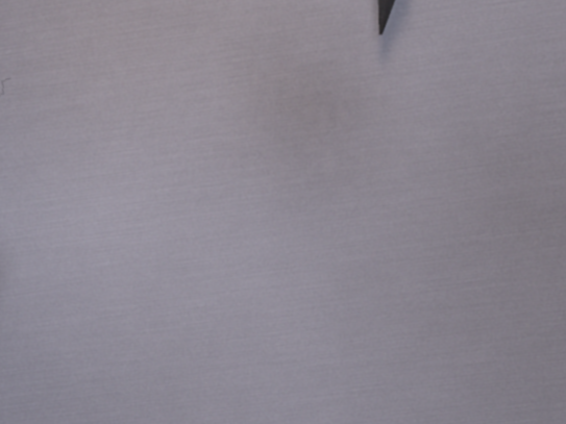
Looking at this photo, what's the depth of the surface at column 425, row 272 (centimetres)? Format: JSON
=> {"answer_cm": 25.9}
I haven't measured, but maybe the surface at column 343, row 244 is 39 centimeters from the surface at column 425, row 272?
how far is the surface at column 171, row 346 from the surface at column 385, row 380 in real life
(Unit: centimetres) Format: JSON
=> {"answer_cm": 10.5}
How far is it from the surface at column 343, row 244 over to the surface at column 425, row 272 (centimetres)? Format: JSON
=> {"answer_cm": 4}
